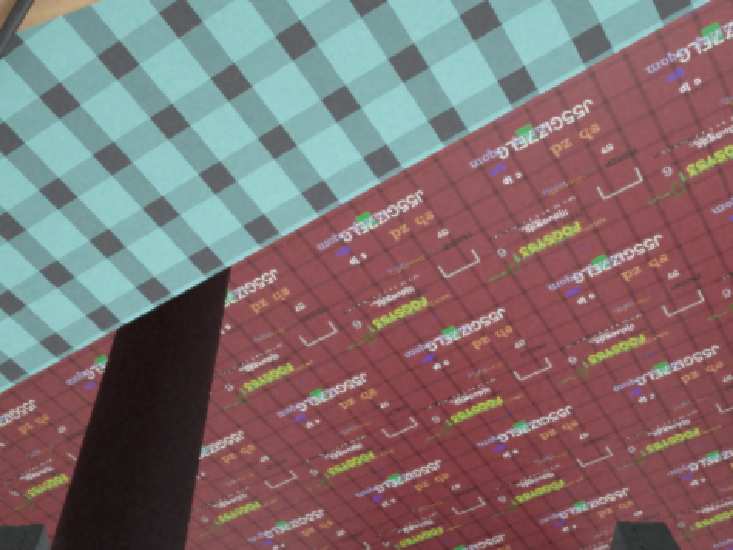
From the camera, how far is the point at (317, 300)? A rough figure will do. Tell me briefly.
Relative to the camera, the point at (317, 300) sits at a depth of 144 centimeters.
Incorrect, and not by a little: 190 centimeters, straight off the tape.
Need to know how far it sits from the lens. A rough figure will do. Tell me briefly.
The camera is separated from the point at (317, 300) by 190 centimeters.
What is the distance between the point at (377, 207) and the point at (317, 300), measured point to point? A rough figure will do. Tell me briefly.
The distance from the point at (377, 207) to the point at (317, 300) is 26 centimeters.
